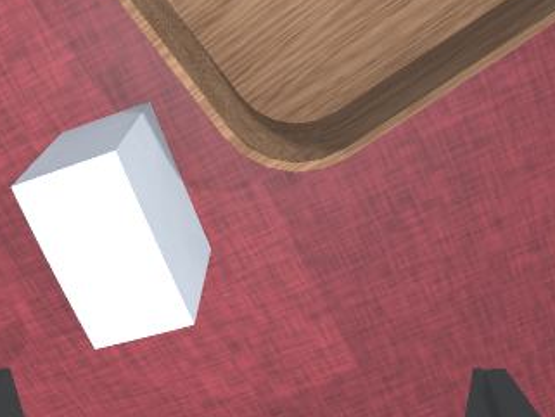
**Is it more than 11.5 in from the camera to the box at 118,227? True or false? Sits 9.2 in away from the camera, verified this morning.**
False

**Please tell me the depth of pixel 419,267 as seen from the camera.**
Relative to the camera, pixel 419,267 sits at a depth of 12.1 in.

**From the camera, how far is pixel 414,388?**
Seen from the camera, pixel 414,388 lies at a depth of 13.3 in.

